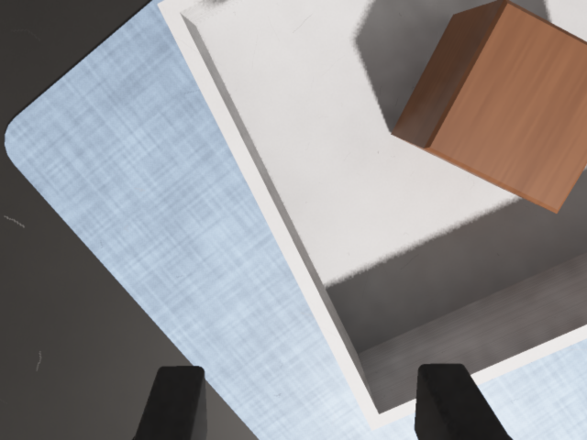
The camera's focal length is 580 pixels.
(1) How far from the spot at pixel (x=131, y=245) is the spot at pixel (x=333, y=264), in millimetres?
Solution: 93mm
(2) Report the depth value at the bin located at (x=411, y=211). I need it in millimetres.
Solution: 266mm
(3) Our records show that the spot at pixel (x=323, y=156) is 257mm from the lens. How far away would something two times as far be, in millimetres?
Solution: 514mm
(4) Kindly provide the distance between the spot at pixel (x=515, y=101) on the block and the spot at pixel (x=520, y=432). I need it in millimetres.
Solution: 181mm
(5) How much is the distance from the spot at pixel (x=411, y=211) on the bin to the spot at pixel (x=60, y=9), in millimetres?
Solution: 175mm
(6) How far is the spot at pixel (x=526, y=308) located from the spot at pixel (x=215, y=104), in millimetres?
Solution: 158mm
